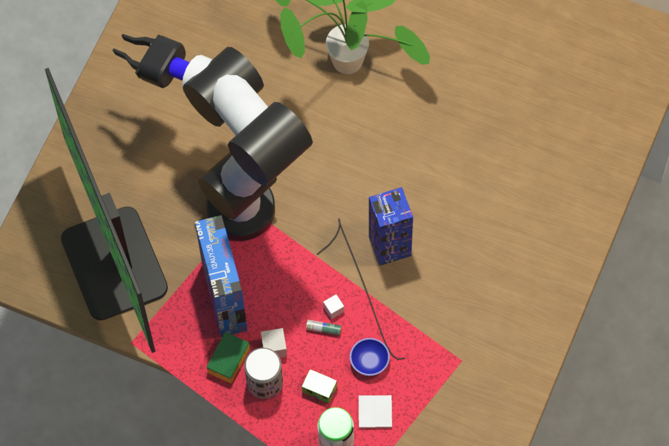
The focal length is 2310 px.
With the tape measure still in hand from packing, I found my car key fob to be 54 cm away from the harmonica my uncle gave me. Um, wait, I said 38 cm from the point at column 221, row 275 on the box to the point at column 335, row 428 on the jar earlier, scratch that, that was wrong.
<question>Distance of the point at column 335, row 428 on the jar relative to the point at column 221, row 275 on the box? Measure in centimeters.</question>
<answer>37</answer>
